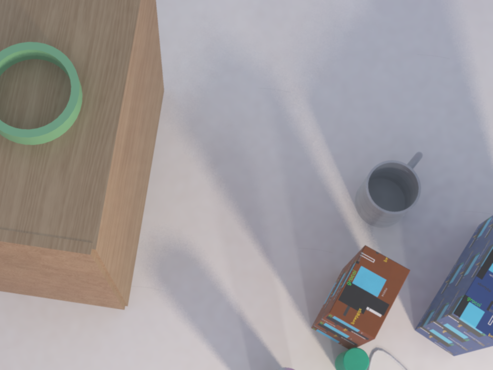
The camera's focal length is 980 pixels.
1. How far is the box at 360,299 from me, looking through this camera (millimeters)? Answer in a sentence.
Measured from the camera, the box at 360,299 is 1118 millimeters away.
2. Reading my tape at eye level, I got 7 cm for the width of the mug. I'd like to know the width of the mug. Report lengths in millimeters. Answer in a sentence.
The true width of the mug is 70 millimeters.
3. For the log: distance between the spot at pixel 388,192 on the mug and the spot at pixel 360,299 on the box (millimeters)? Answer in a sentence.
Measured point to point, the spot at pixel 388,192 on the mug and the spot at pixel 360,299 on the box are 244 millimeters apart.
